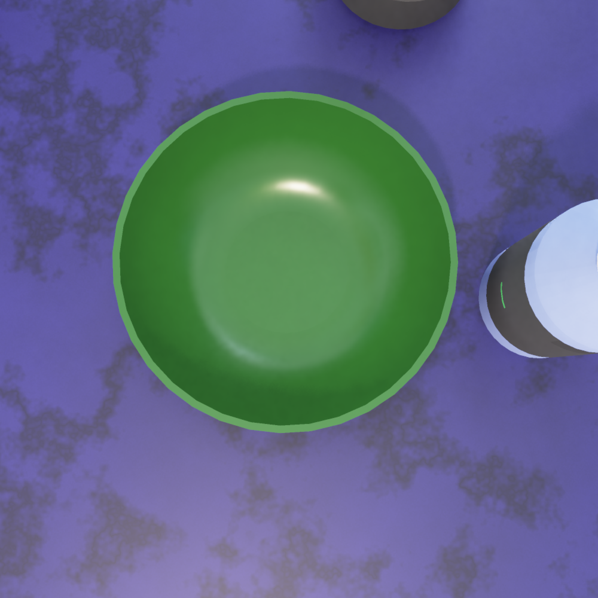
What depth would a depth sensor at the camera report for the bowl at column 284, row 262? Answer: Close to 35.4cm.
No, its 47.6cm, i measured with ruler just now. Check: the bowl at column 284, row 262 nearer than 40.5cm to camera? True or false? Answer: false
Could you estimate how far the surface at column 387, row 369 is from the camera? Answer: 43.4cm.
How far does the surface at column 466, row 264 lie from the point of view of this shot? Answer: 48.1cm.
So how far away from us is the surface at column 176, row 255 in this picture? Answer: 46.3cm from the camera.
